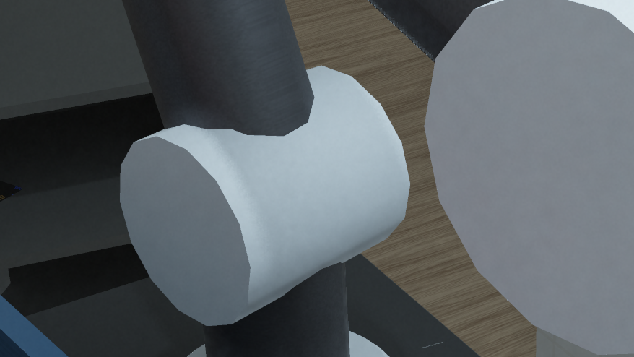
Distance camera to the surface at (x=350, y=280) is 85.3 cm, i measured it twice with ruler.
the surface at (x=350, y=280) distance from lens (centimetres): 85.3
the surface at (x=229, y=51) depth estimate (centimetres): 61.3
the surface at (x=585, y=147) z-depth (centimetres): 32.2
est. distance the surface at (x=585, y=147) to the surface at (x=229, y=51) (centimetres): 31
